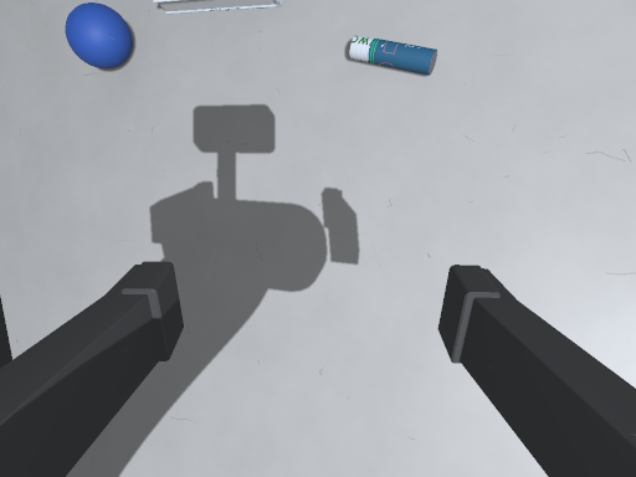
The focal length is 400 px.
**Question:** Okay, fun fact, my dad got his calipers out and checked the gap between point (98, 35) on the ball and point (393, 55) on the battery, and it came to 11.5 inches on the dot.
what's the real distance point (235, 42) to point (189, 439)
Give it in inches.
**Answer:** Approx. 15.5 inches

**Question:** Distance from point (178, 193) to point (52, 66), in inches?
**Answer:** Approx. 9.9 inches

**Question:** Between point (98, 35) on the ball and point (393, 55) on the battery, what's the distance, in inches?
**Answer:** 11.5 inches

